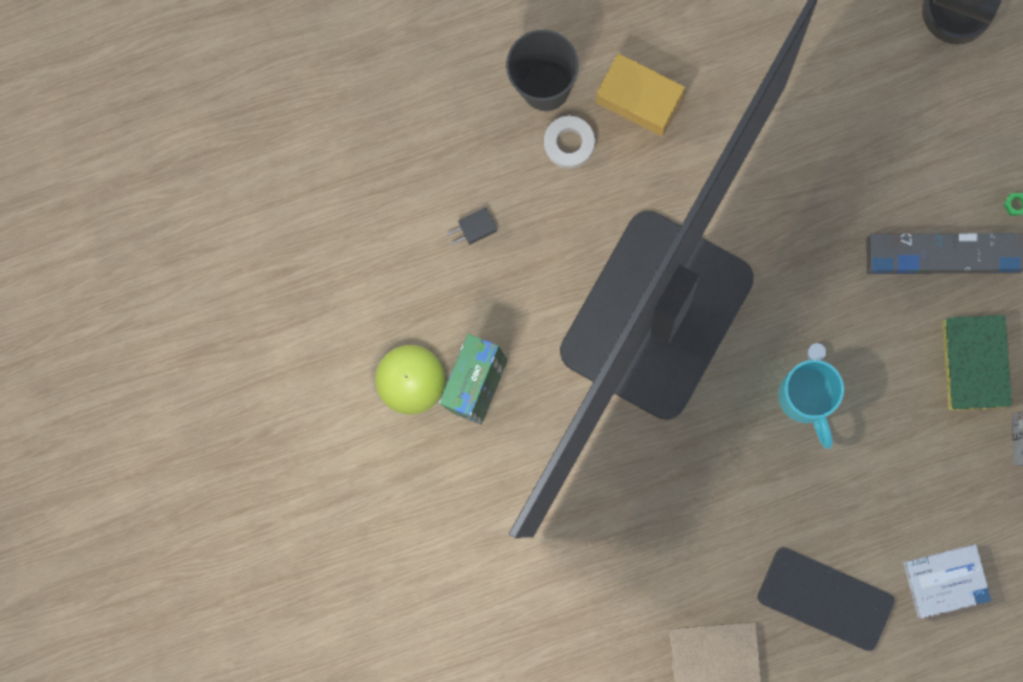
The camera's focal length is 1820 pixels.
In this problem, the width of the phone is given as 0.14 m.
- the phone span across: 0.14 m
